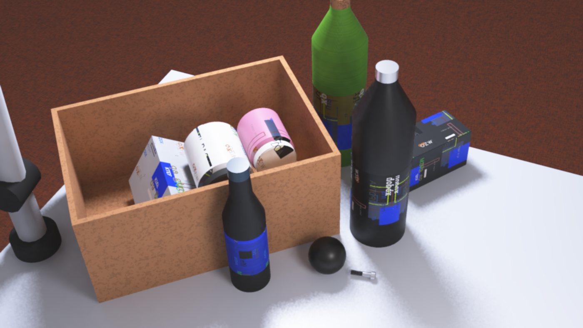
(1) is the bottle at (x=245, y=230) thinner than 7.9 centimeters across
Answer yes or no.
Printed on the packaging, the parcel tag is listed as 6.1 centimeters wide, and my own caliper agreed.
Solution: Yes.
